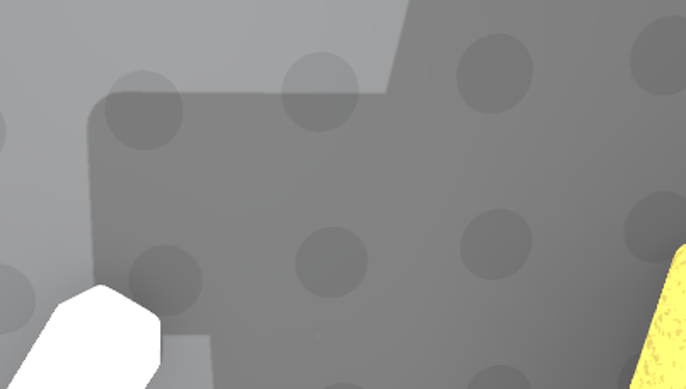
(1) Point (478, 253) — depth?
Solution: 4.6 inches
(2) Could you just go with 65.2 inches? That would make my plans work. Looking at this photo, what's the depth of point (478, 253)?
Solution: 4.6 inches
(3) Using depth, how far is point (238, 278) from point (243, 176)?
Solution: 0.7 inches
